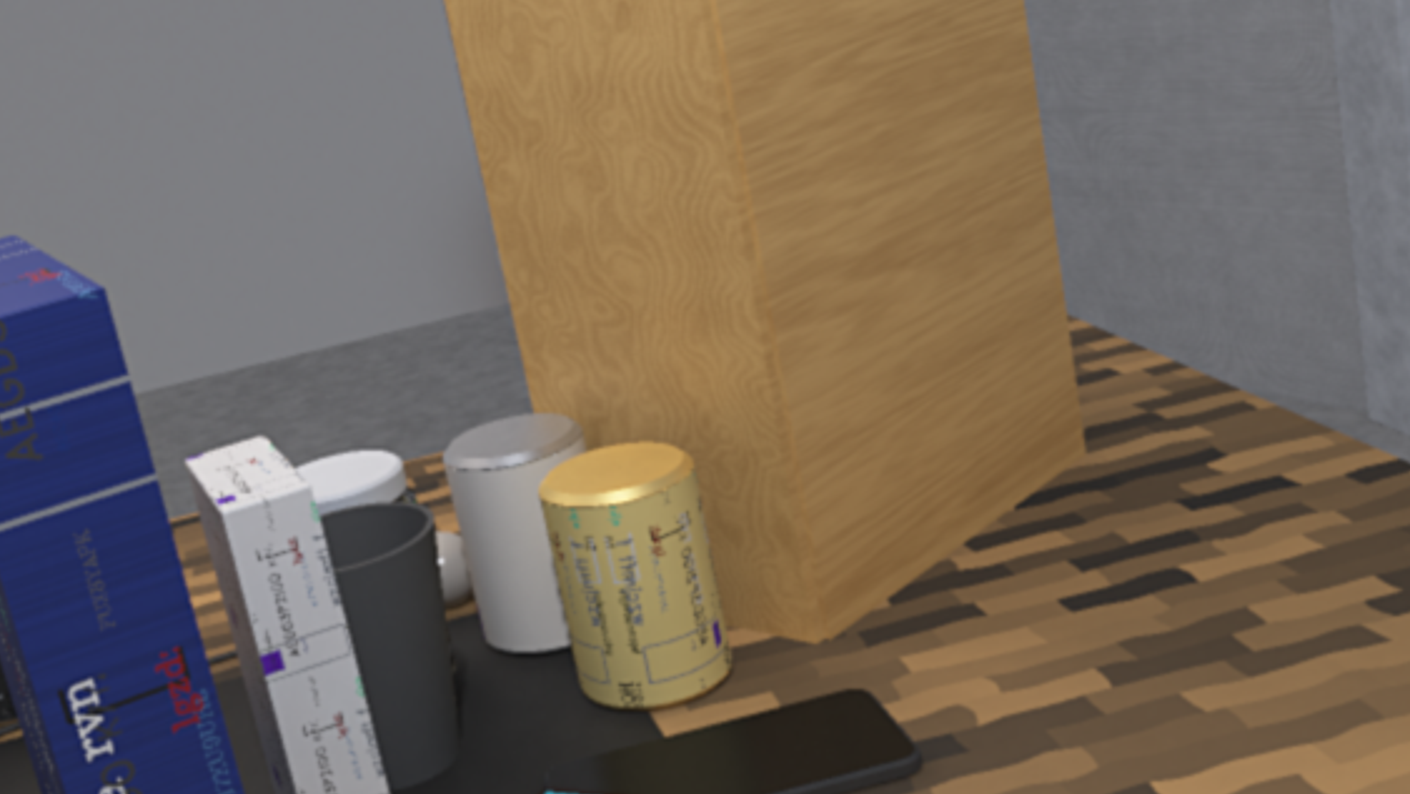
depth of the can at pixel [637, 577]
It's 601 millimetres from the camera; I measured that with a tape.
601 millimetres
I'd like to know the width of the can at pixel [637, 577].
~55 millimetres
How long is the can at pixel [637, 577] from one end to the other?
~94 millimetres
